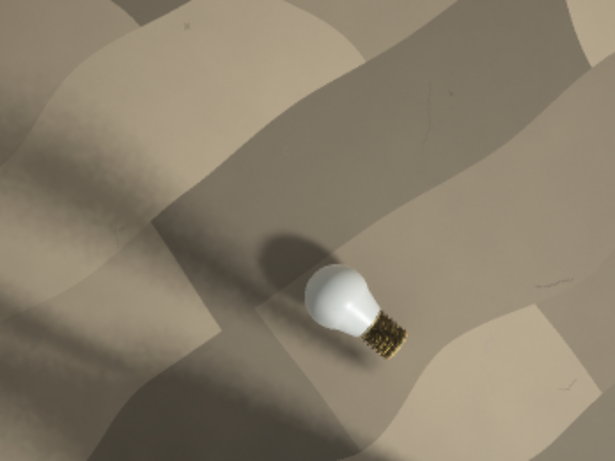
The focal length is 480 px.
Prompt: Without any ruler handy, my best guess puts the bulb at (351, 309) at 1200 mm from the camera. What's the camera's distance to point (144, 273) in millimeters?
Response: 201 mm.

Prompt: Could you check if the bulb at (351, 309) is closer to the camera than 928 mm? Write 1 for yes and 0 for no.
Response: 1

